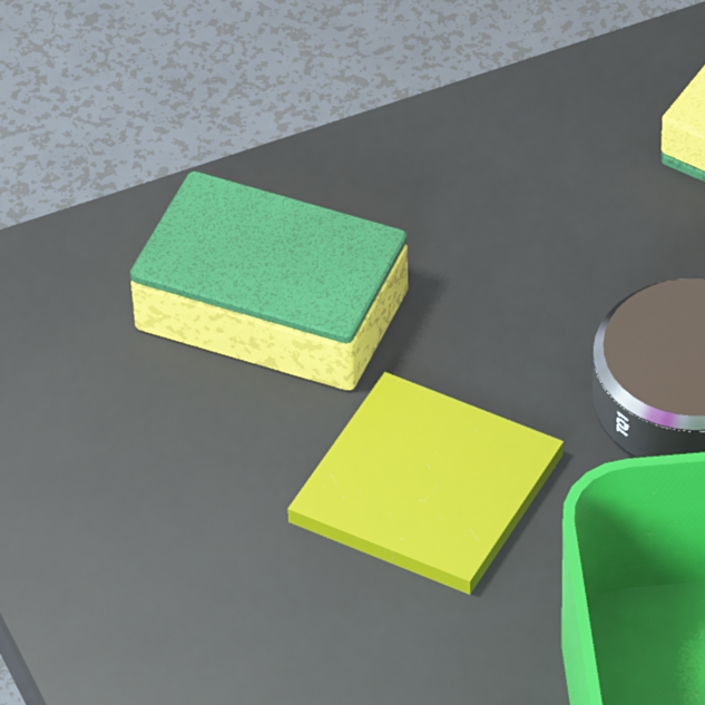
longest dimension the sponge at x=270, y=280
0.11 m
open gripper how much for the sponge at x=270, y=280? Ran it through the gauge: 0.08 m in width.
0.08 m
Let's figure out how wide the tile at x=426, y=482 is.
0.09 m
